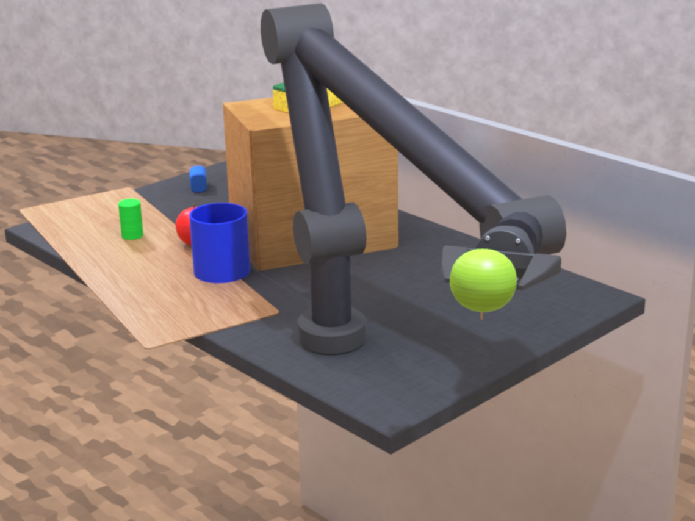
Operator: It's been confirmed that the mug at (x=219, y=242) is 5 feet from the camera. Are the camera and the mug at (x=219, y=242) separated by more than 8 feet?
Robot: nope
